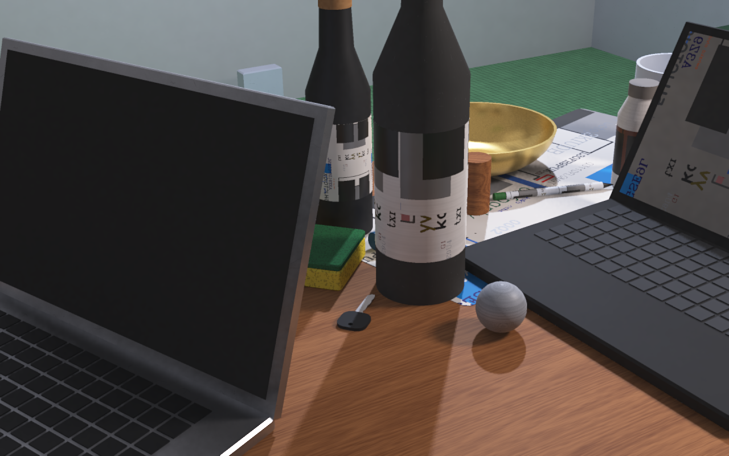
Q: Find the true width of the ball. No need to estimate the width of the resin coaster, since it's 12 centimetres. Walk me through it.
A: Distance: about 71.4 cm
Opposite edges: (475, 307), (526, 307)
Size in pixels = 526 - 475 = 51 px
Focal length: about 930 px
Actual size = distance * size in pixels / focal length = 71.4 * 51 / 930 = 3.9 cm
